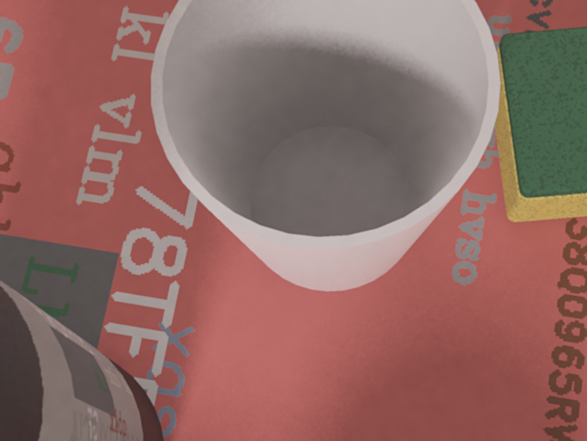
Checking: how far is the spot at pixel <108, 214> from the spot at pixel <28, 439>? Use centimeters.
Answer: ~18.4cm
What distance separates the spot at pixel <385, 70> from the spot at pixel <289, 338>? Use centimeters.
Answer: ~9.9cm
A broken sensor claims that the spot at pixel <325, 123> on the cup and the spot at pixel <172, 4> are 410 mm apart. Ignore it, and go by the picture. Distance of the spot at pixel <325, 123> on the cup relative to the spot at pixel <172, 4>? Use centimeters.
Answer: ~7.9cm
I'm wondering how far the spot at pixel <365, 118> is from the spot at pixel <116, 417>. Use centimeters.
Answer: ~14.6cm
